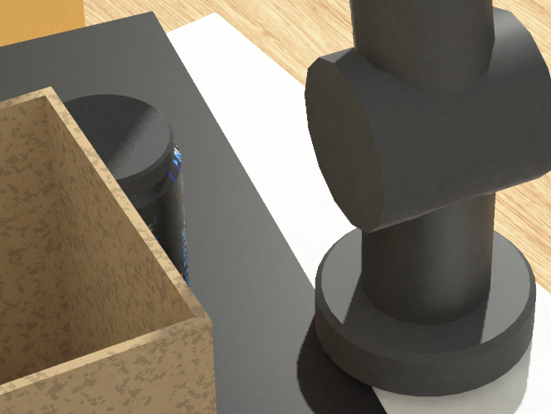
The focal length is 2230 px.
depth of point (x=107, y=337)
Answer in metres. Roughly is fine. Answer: 1.2 meters
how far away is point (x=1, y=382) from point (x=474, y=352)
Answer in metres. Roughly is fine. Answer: 0.3 meters
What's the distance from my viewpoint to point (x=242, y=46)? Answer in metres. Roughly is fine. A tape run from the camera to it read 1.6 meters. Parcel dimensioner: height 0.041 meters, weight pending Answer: 1.6 meters
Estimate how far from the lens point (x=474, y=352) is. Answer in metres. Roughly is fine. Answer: 1.3 meters
